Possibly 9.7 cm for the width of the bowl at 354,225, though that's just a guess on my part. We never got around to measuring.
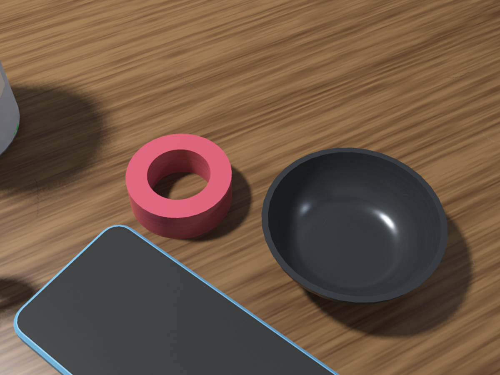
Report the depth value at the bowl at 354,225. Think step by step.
True size ~ 8.6 cm
Edges: (262, 226), (447, 226)
Size in the image = 447 - 262 = 185 px
Focal length ~ 690 px
Depth = focal length * true size / size in the image = 690 * 8.6 / 185 = 32.1 cm
